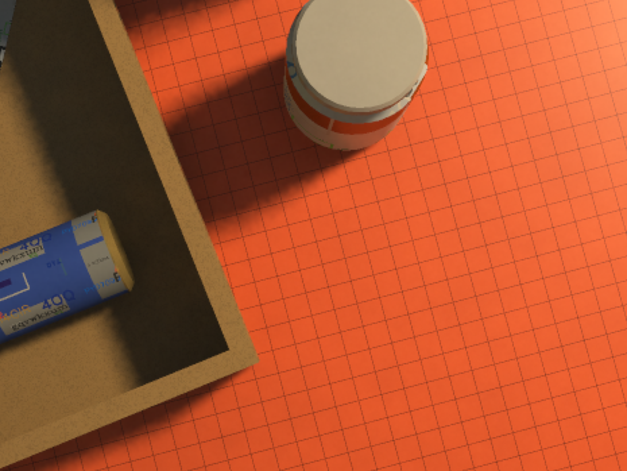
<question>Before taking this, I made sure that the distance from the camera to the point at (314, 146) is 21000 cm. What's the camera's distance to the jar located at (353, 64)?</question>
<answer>70 cm</answer>
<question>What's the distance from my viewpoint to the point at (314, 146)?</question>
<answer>21000 cm can't be right. It looks like about 82.7 cm.</answer>
